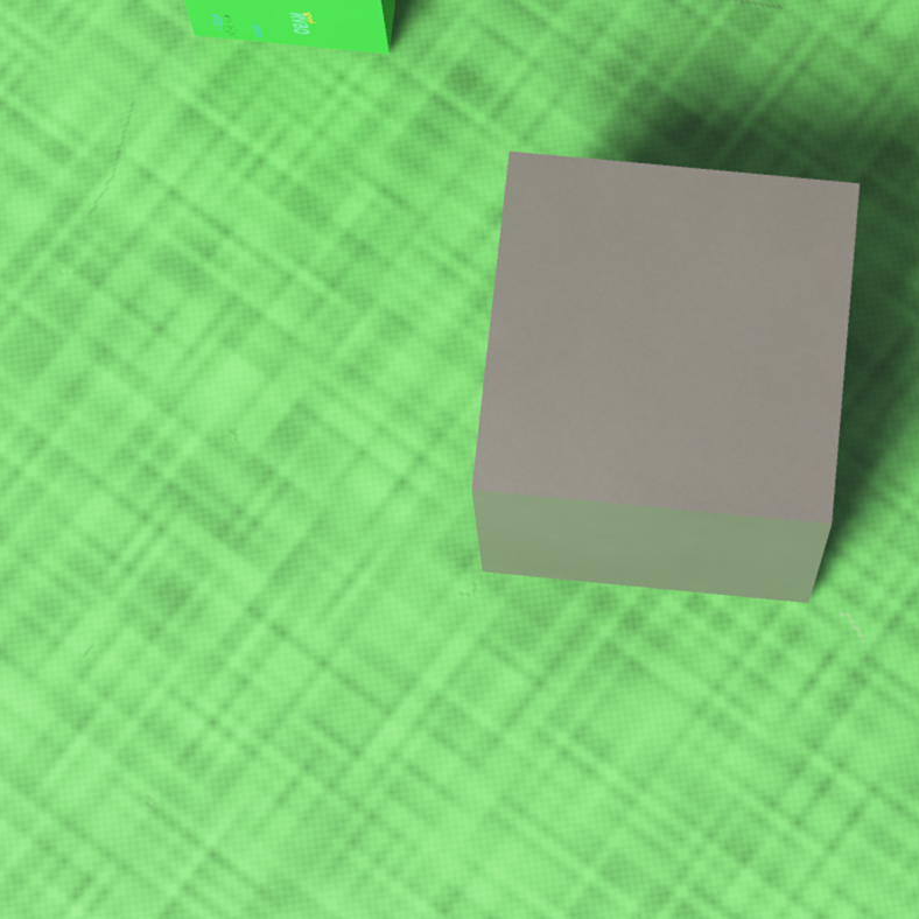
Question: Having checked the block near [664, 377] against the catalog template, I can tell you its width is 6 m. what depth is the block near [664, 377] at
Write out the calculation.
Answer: 6 m can't be right, so I'll go by the picture.
Physical size ~ 5.8 cm
Endpoints: (487, 360), (841, 394)
Size in pixels = sqrt((841 - 487)**2 + (394 - 360)**2) = 356 px
Focal length ~ 3350 px
Distance from the camera = focal length * physical size / size in pixels = 3350 * 5.8 / 356 = 54.6 cm
